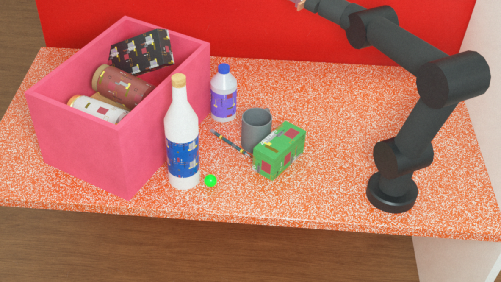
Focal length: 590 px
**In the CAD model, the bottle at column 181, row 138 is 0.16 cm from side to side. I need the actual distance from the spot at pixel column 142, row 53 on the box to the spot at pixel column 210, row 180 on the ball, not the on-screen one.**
I'd say 37 cm.

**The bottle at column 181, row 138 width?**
Roughly 7 cm. The 0.16 cm figure must have the wrong number or unit.

